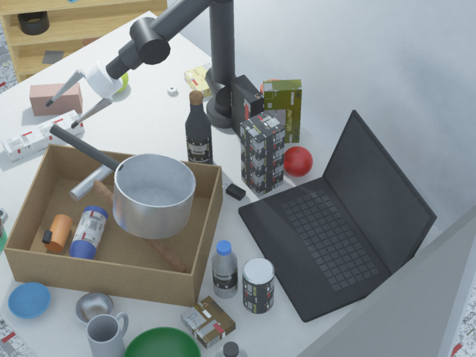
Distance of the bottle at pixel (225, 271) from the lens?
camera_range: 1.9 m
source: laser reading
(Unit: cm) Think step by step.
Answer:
Depth = 190.0 cm (as stated)
So the depth is 190.0 cm.
